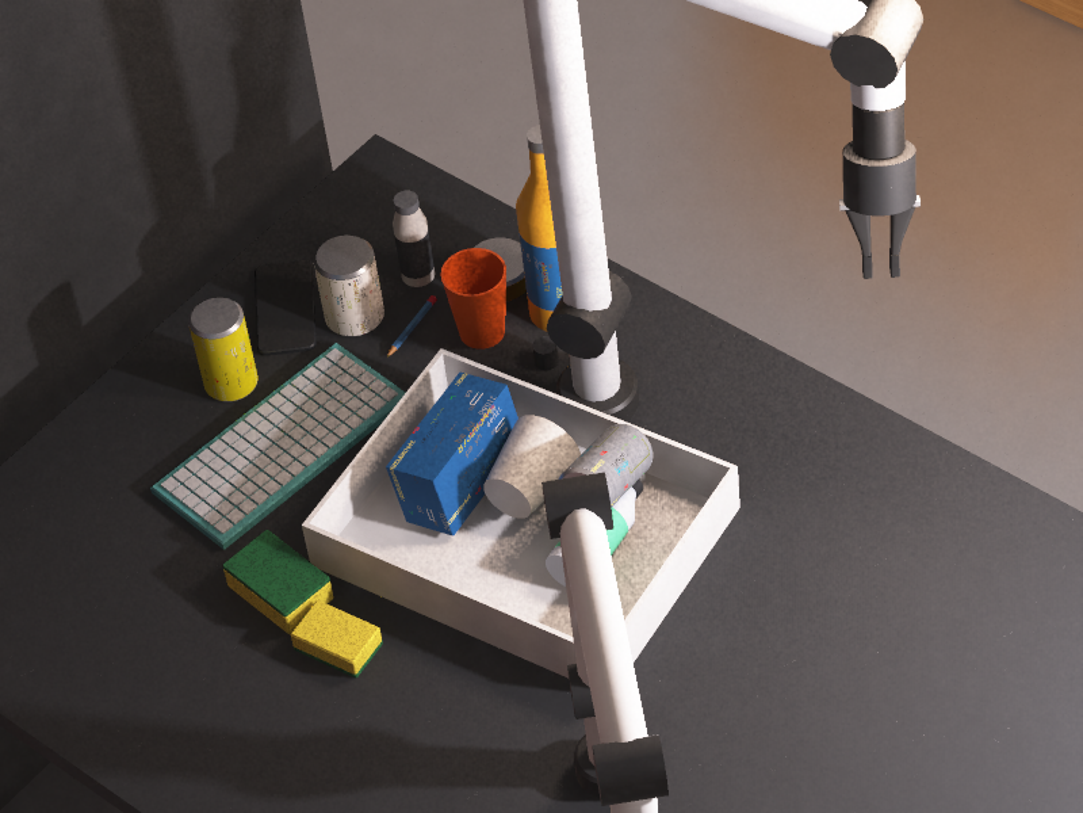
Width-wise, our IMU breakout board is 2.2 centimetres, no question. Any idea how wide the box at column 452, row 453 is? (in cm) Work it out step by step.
Distance from the camera: about 365.2 cm
Edges: (419, 425), (487, 476)
Apparent size = sqrt((487 - 419)^2 + (476 - 425)^2) = 85 px
Focal length: about 3160 px
Real size = distance from the camera * apparent size / focal length = 365.2 * 85 / 3160 = 9.8 cm
